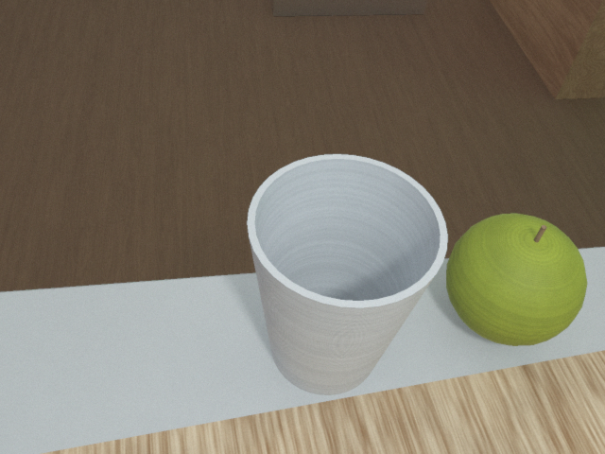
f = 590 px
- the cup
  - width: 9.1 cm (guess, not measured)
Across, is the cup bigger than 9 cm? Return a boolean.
False
